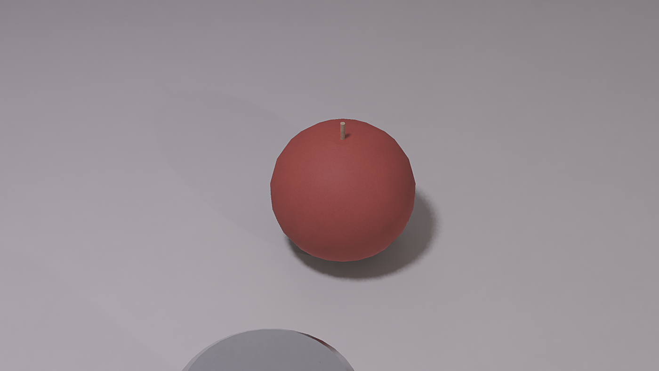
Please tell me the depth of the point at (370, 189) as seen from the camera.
About 0.603 m.
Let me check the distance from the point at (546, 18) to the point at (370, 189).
About 0.289 m.
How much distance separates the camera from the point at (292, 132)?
About 0.735 m.
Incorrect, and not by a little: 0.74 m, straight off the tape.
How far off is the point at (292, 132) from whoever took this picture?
0.74 m.
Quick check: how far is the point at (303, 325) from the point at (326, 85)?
About 0.211 m.
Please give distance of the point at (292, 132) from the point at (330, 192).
About 0.142 m.
